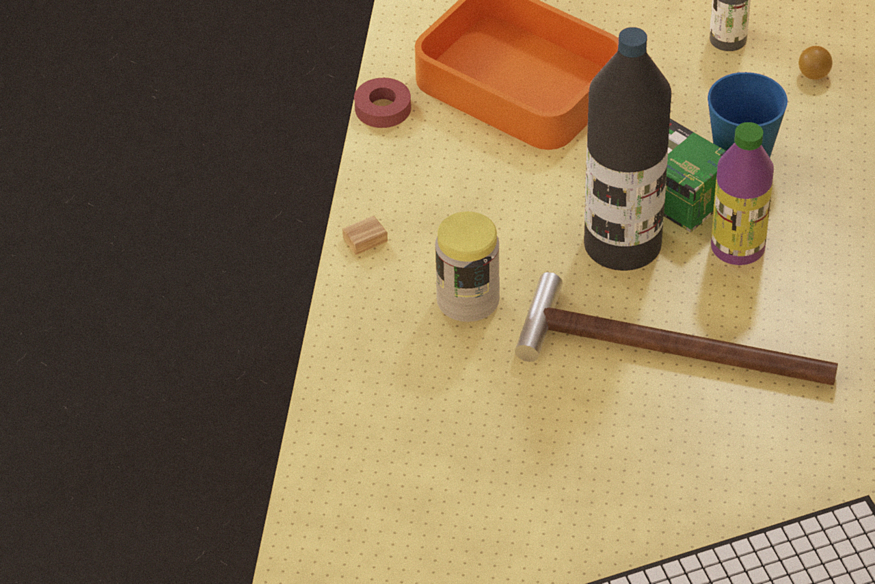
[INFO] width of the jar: 0.07 m.
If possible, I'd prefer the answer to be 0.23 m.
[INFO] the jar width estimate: 0.07 m.
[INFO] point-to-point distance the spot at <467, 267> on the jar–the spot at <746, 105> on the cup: 0.44 m.
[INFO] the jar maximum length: 0.12 m.
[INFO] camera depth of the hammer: 2.8 m.
